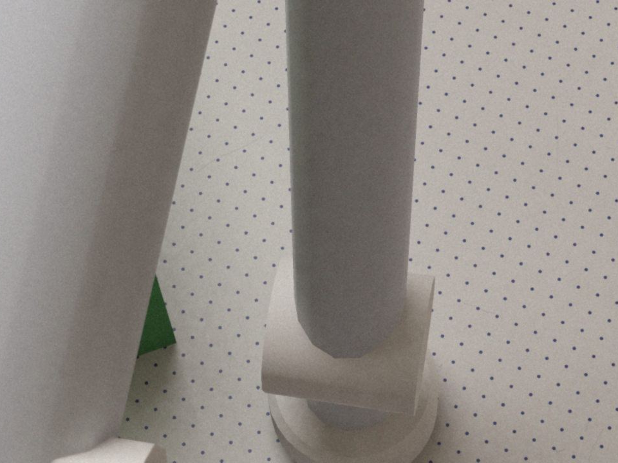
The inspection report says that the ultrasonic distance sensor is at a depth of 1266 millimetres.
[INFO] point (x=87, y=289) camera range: 348 millimetres.
